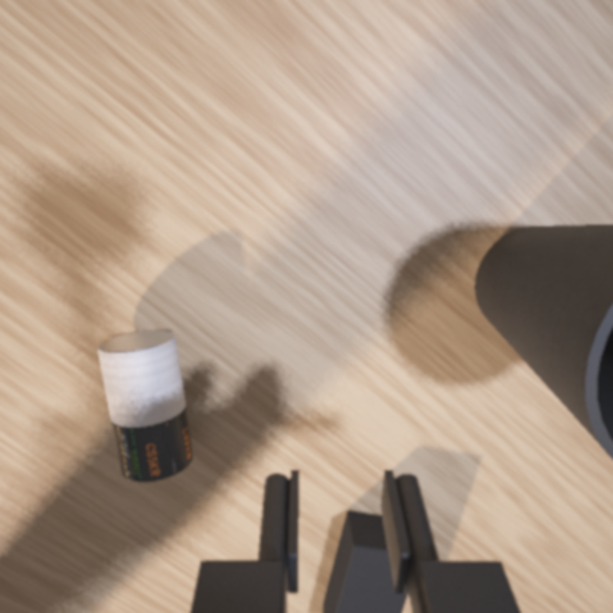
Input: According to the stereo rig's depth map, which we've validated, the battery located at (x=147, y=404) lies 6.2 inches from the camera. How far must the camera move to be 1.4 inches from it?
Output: 4.8 inches
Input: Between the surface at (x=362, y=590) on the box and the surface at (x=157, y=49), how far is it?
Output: around 7.5 inches
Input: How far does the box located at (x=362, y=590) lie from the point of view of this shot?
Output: around 7.1 inches
